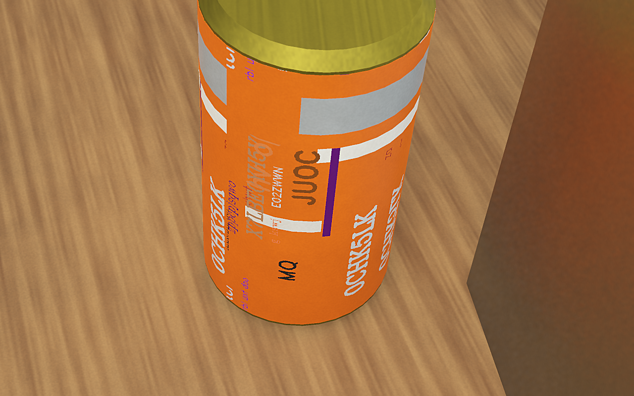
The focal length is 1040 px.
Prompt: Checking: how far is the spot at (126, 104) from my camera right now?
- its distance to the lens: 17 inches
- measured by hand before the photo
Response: 17 inches

